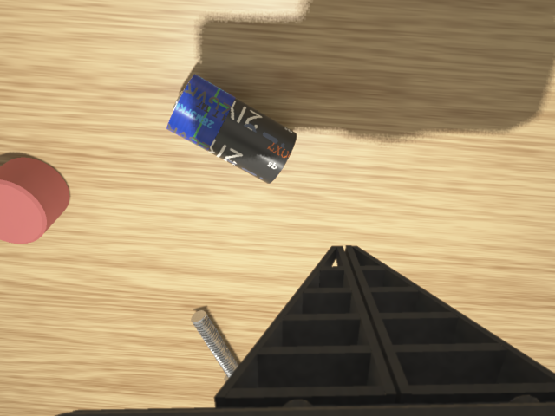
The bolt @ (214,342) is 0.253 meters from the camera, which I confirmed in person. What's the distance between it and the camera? 0.253 meters
